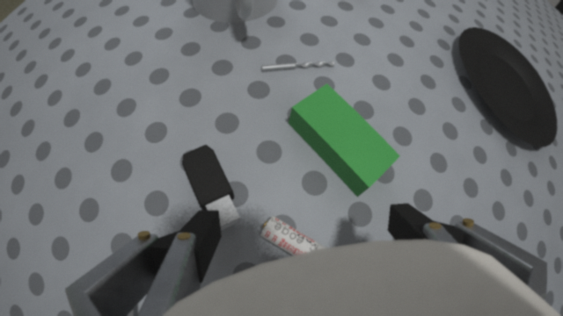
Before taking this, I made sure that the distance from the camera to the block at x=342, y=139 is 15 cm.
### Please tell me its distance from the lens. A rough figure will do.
15 cm

